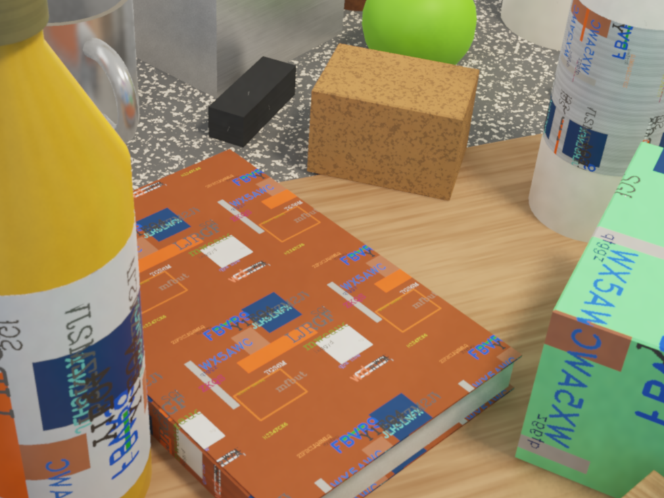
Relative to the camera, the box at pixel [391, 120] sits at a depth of 52.3 centimeters.
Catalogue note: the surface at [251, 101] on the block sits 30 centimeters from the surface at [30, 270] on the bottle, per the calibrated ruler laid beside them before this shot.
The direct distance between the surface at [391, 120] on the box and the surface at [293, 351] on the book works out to 15.2 centimeters.
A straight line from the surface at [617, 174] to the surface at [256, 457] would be 22.8 centimeters long.
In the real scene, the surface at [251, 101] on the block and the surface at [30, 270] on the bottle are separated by 30 centimeters, point to point.
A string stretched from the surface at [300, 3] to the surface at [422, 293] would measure 24.9 centimeters.
